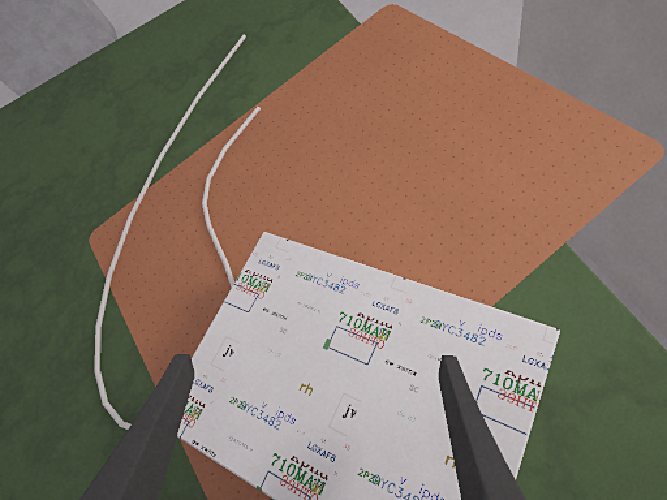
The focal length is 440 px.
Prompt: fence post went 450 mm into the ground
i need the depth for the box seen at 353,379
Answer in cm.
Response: Depth: 19.3 cm.

